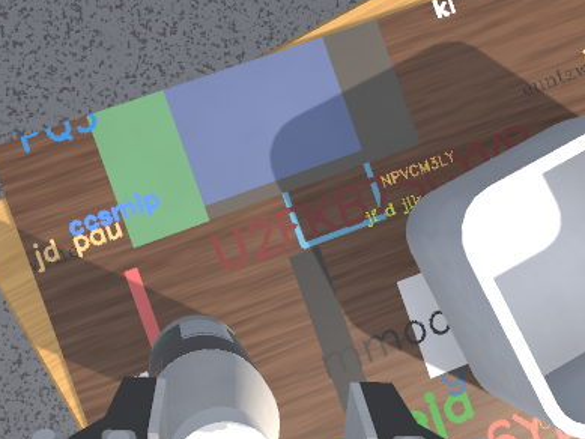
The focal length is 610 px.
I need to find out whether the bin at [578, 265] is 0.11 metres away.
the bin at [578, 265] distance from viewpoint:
0.331 metres
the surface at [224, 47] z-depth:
1.113 metres
